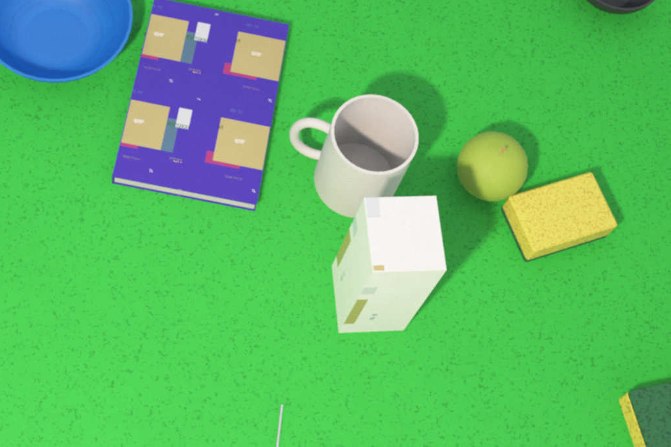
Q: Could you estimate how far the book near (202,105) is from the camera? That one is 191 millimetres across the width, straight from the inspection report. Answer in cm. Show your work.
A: Real size = 19.1 cm (given)
Opposite edges: (132, 90), (271, 117)
Apparent size = sqrt((271 - 132)**2 + (117 - 90)**2) = 142 px
Focal length ~ 1280 px
Depth = focal length * real size / apparent size = 1280 * 19.1 / 142 = 172.2 cm
